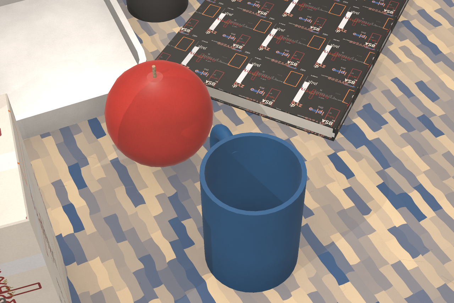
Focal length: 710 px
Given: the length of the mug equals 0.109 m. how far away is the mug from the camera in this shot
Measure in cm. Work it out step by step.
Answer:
Physical span = 10.9 cm, as given
Endpoints: (239, 291), (258, 132)
Span in the image = sqrt((258 - 239)^2 + (291 - 132)^2) = 160 px
Distance from the camera = focal length * physical span / span in the image = 710 * 10.9 / 160 = 48.4 cm
